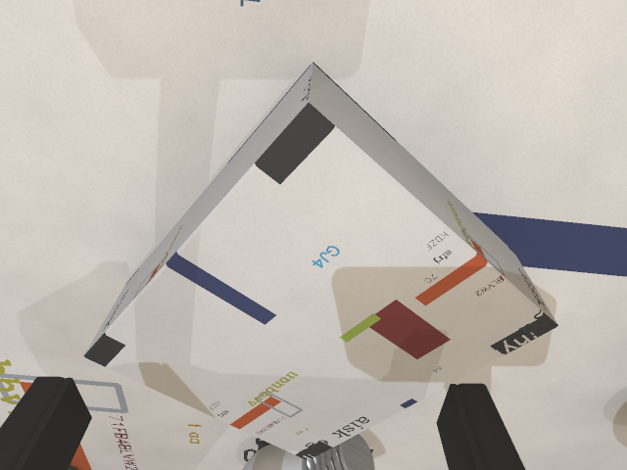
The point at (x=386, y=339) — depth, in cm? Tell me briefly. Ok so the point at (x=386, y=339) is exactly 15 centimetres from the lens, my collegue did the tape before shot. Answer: 15 centimetres.
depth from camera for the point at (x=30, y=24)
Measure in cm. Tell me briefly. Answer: Depth: 13.3 centimetres.
